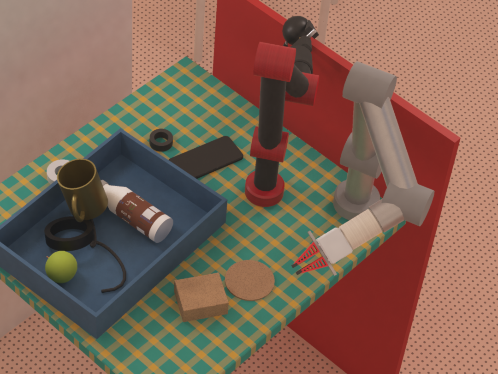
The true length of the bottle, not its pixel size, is 0.5 feet.
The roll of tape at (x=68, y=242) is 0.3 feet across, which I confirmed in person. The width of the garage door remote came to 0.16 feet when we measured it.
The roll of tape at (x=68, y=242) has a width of 0.3 feet.
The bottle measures 0.2 feet across.
